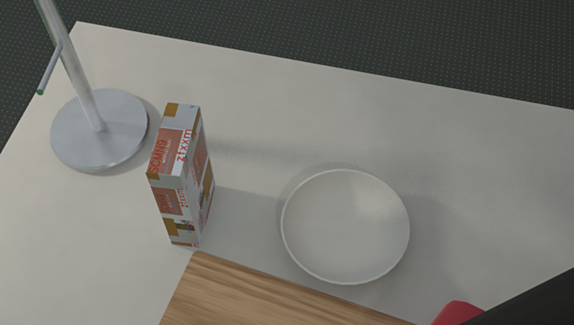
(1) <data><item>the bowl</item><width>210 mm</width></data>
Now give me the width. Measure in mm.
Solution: The answer is 210 mm.
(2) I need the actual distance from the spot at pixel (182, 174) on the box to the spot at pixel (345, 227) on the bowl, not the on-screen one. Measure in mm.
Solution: It comes to 331 mm.
